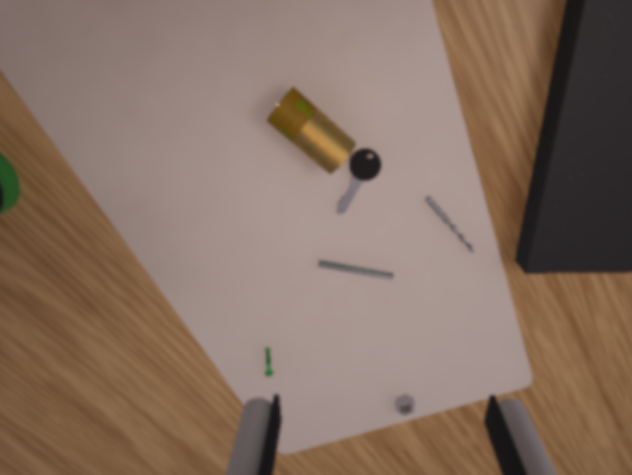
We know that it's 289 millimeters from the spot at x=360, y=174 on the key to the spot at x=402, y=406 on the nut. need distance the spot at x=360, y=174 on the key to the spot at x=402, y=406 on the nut 289 millimeters
